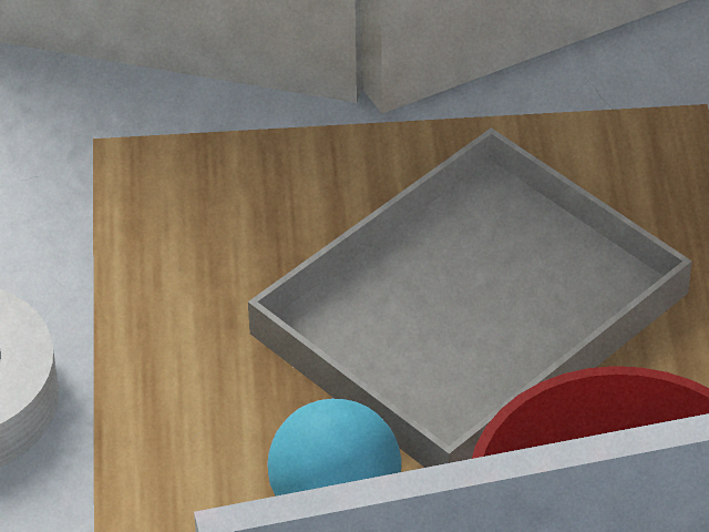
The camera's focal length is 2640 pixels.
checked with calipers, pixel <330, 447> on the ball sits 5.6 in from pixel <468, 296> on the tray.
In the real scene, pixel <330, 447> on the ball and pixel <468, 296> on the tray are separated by 5.6 in, point to point.
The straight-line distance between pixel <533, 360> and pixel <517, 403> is 6.1 in.
